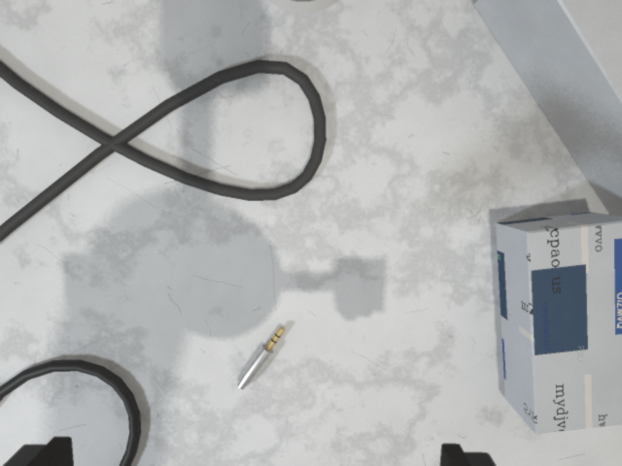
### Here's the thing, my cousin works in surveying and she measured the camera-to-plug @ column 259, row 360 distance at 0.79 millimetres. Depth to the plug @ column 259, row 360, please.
I think there's been a mix-up: it looks like 224 millimetres, not 0.79 millimetres.

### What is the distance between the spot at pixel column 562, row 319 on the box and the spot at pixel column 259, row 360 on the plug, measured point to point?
Approximately 146 millimetres.

